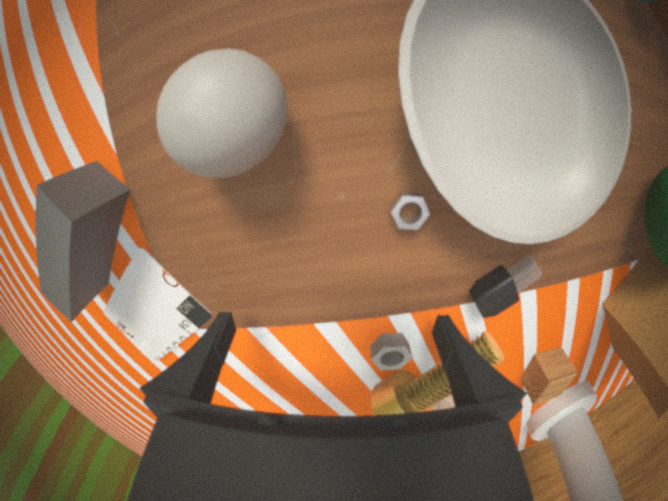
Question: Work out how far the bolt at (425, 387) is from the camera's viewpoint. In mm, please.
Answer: 128 mm

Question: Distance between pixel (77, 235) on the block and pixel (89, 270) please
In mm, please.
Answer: 34 mm

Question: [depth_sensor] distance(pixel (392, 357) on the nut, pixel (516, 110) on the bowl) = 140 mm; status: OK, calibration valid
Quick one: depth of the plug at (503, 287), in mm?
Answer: 110 mm

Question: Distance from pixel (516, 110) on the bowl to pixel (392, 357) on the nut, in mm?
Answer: 140 mm

